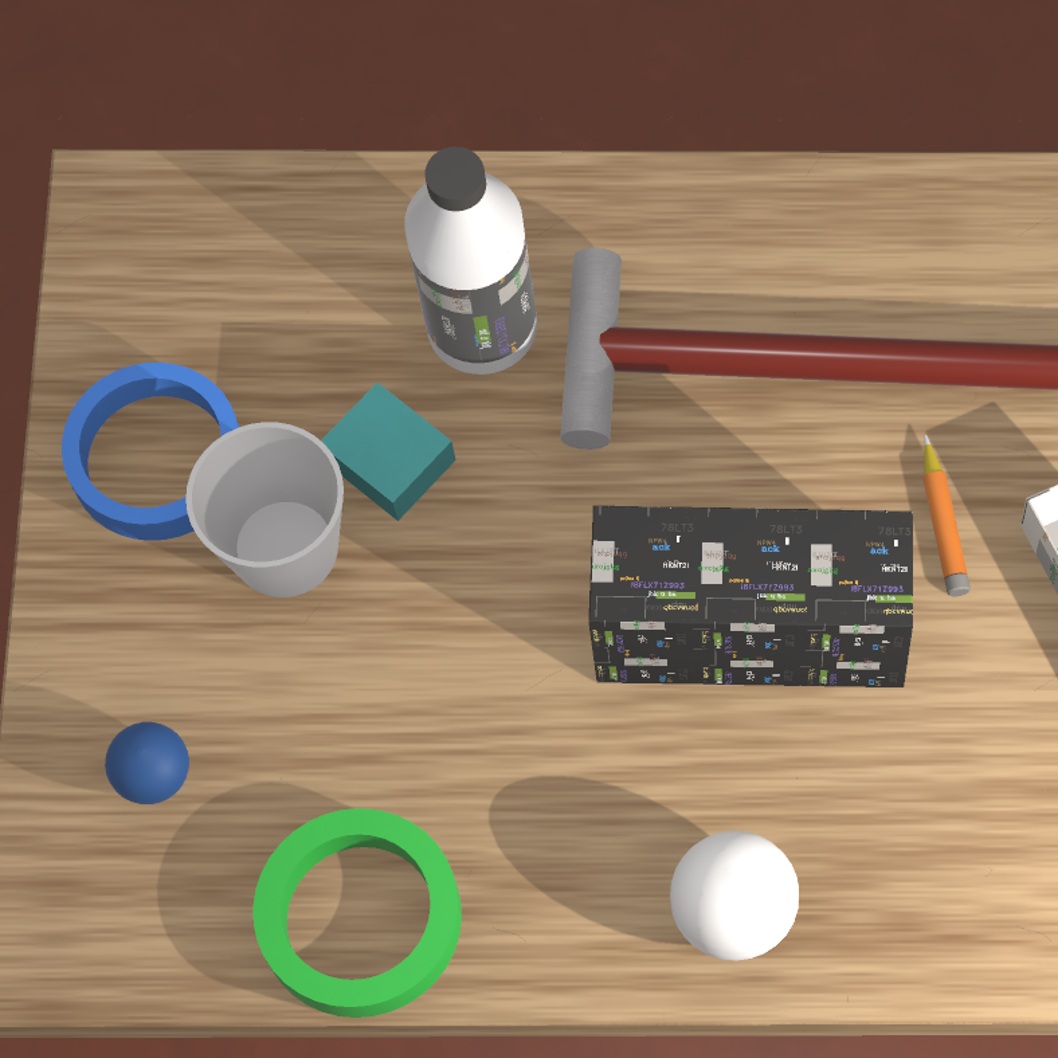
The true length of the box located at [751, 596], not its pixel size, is 0.16 m.
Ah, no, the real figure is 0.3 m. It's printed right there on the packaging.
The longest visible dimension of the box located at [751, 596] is 0.3 m.
